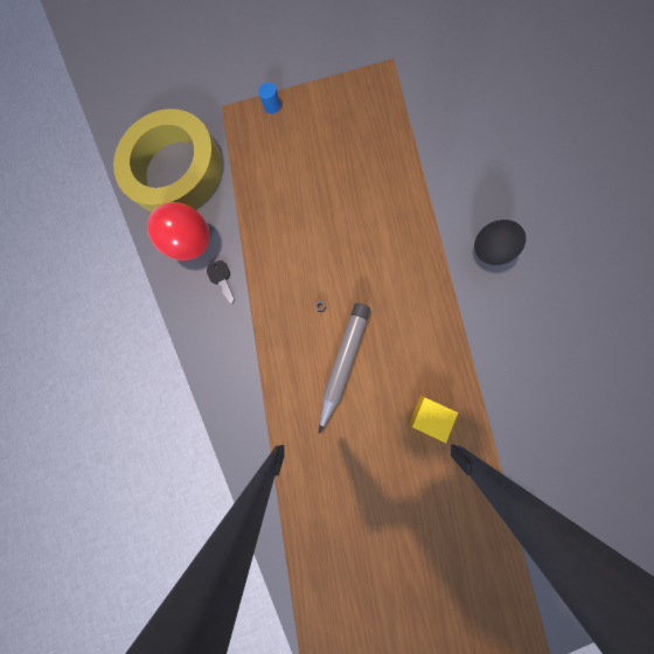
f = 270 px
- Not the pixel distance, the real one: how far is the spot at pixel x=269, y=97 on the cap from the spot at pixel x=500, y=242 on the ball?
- 28.4 cm
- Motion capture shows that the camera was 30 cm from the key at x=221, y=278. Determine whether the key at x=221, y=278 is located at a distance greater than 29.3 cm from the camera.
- Yes
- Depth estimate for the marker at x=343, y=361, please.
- 25.9 cm
